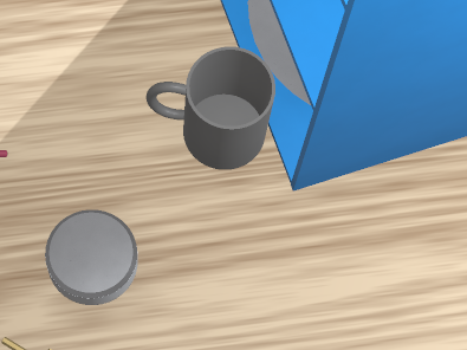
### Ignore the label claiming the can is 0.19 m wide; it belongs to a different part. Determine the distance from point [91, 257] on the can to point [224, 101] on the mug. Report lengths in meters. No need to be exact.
Roughly 0.21 m.

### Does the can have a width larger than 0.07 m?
yes

